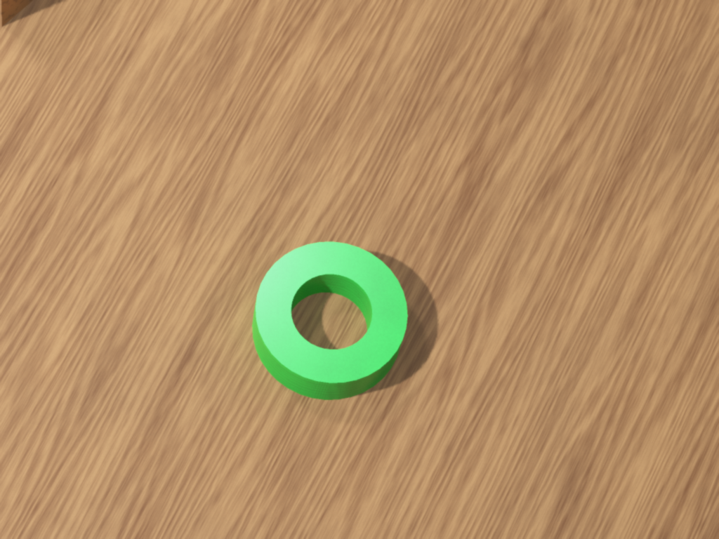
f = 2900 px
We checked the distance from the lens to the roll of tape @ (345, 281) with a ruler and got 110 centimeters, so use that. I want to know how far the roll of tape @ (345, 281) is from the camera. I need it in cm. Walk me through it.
Distance = 110.0 cm (as stated)
There's nothing to calculate: the depth is 110.0 cm.
